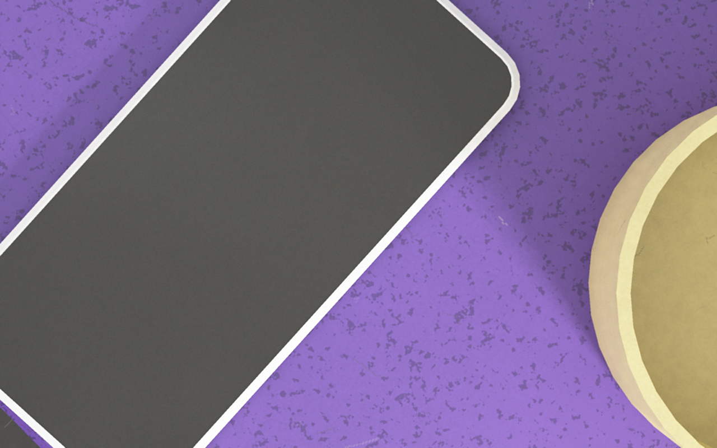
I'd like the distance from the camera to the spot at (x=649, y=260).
approximately 0.702 m
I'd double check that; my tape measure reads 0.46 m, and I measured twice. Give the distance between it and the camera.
0.46 m
